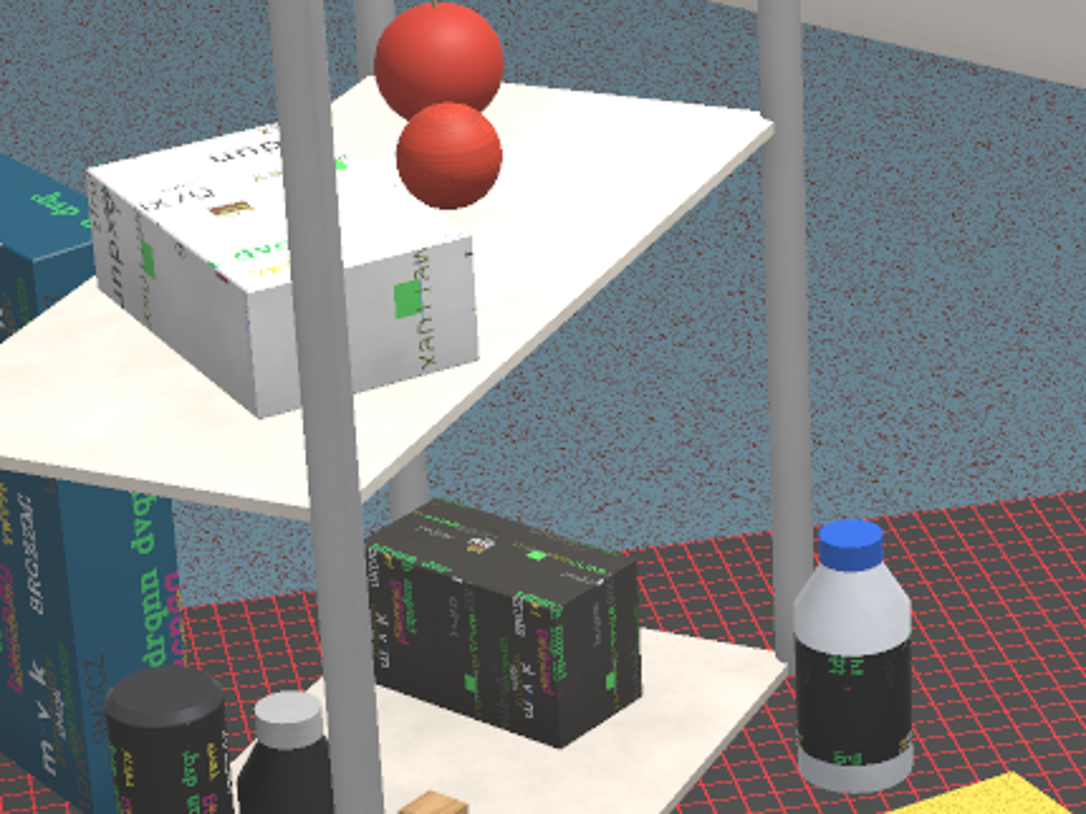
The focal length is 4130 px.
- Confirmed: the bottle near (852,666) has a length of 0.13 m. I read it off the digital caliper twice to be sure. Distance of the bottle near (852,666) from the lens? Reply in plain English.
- 1.91 m.
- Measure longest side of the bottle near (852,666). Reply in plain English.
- 0.13 m.
